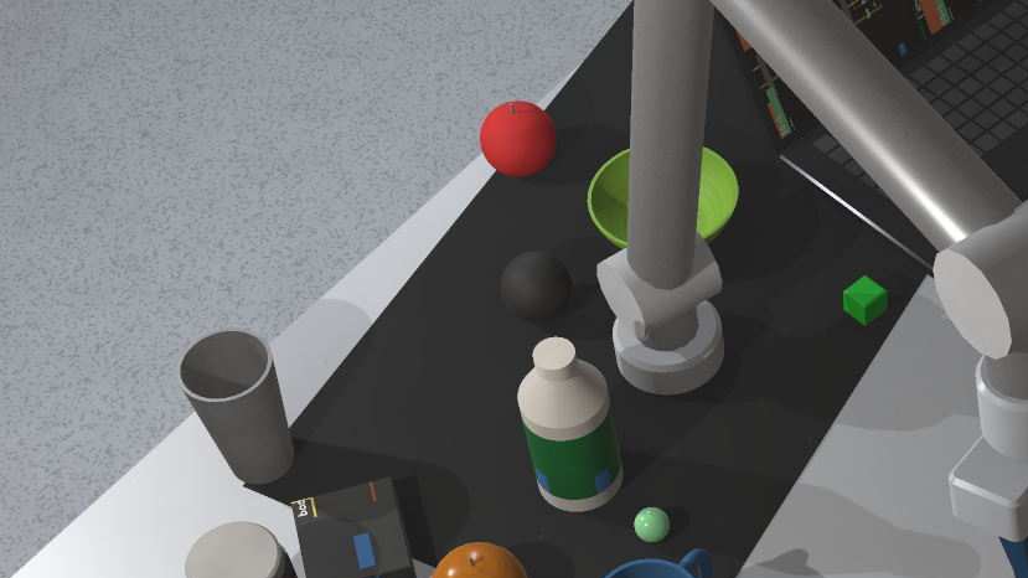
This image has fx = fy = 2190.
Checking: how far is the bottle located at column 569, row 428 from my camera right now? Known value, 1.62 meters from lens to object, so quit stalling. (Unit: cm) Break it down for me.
Depth = 162.0 cm (from the question)
Answer: 162.0 cm
